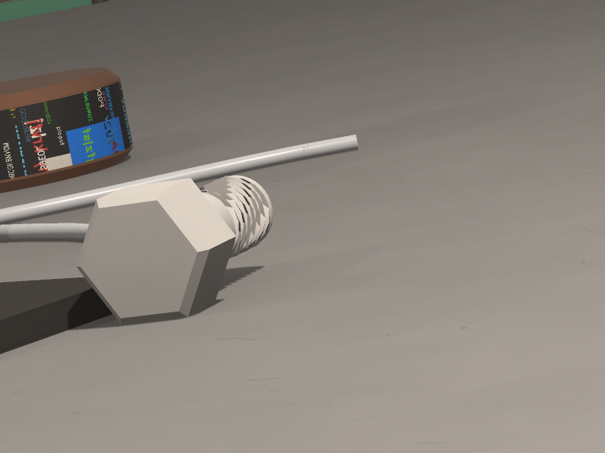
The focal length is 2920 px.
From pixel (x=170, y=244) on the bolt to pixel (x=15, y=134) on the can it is 37.7 cm.
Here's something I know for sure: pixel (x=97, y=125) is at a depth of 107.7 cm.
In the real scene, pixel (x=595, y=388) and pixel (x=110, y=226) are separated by 19.9 cm, point to point.
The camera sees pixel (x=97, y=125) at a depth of 107.7 cm.
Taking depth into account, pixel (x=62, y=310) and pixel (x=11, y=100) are 35.9 cm apart.
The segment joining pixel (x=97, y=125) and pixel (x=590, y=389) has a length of 56.7 cm.
